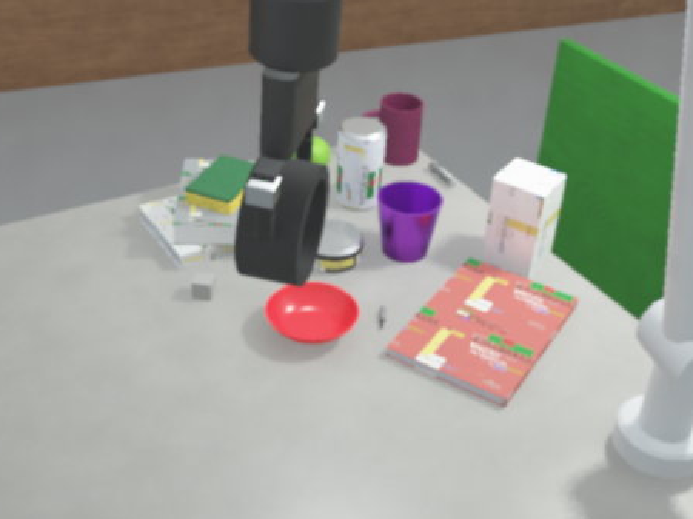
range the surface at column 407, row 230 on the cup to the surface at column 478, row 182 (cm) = 203.2
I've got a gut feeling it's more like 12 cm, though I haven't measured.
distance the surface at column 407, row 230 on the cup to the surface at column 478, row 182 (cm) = 203.2
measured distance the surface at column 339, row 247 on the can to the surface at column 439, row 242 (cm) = 16.2
